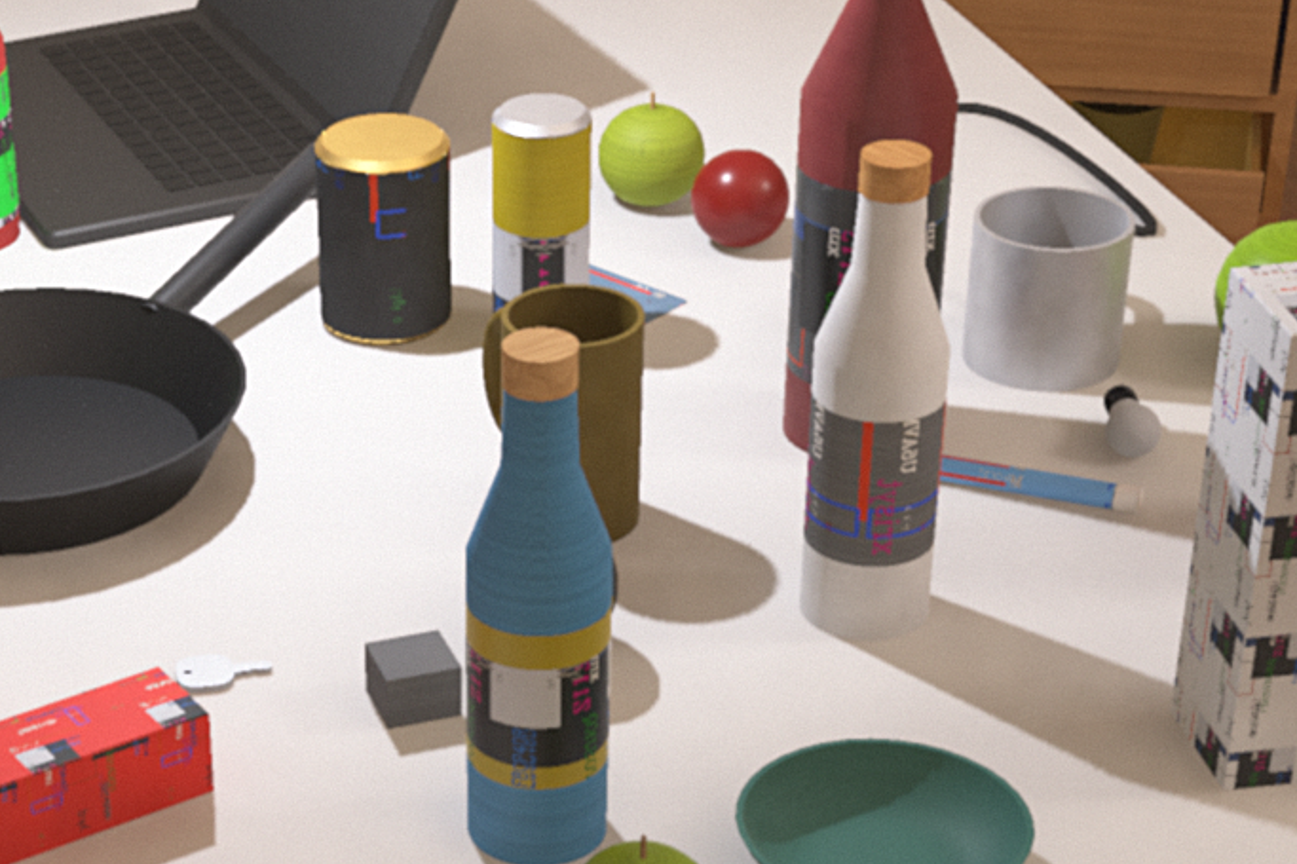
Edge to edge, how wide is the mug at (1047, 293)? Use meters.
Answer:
about 0.08 m
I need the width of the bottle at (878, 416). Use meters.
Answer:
about 0.06 m
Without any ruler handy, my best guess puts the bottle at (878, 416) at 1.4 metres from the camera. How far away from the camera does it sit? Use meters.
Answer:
about 1.41 m
